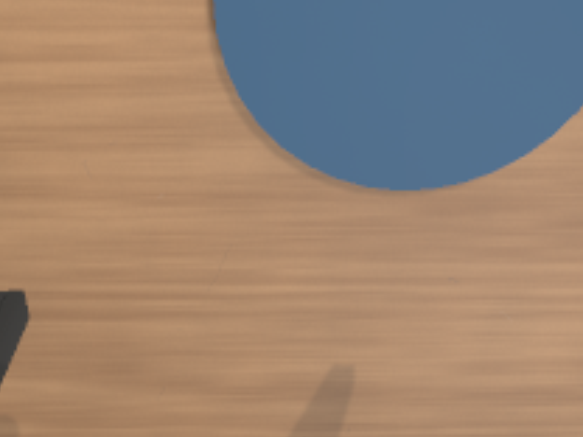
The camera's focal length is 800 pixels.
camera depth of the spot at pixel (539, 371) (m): 0.235
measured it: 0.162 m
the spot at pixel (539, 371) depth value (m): 0.162
